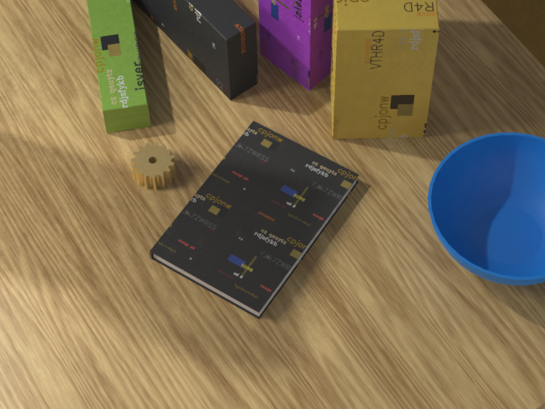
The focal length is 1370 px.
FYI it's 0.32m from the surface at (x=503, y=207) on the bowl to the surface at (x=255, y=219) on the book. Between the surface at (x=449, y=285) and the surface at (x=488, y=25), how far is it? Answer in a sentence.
The 3D distance between the surface at (x=488, y=25) and the surface at (x=449, y=285) comes to 0.43m.
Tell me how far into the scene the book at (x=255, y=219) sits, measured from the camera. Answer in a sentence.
Along the camera's viewing axis, the book at (x=255, y=219) is 1.74m out.
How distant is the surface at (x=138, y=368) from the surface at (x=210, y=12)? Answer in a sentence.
The segment joining the surface at (x=210, y=12) and the surface at (x=138, y=368) has a length of 0.47m.
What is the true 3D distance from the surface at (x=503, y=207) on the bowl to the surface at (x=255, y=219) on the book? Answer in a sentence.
Going straight from the surface at (x=503, y=207) on the bowl to the surface at (x=255, y=219) on the book covers 0.32m.
